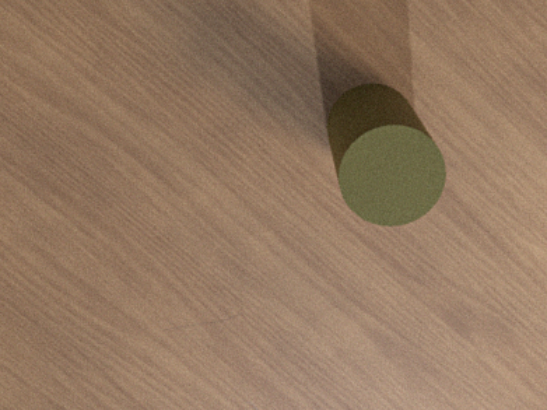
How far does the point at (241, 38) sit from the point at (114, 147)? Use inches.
2.8

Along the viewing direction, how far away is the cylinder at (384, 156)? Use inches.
11.3

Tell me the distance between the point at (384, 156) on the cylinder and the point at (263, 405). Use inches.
6.3

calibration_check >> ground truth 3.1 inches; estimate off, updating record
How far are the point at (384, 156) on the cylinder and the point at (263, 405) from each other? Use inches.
3.1

